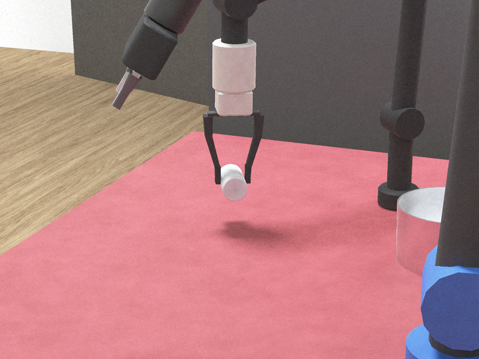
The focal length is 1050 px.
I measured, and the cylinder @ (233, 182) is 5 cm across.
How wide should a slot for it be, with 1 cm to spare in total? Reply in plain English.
It works out to 6 cm.
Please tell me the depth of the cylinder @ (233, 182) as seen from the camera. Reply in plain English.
Seen from the camera, the cylinder @ (233, 182) lies at a depth of 215 cm.
